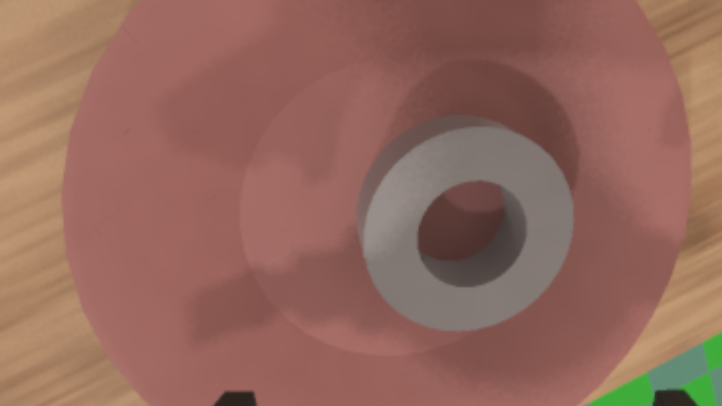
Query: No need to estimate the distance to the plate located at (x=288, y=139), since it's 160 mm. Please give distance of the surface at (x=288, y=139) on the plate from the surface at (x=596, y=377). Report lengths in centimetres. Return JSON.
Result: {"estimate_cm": 12.6}
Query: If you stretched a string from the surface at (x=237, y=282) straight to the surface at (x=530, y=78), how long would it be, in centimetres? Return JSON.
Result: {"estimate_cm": 10.4}
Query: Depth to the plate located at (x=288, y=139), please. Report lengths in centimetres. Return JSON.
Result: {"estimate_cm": 16}
